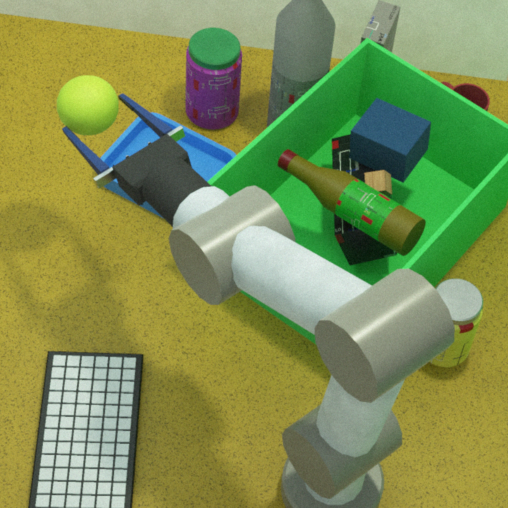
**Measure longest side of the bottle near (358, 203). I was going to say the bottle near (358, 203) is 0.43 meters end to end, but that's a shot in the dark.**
Around 0.24 meters, longest side.

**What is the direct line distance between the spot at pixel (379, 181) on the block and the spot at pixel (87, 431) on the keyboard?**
The distance is about 0.54 meters.

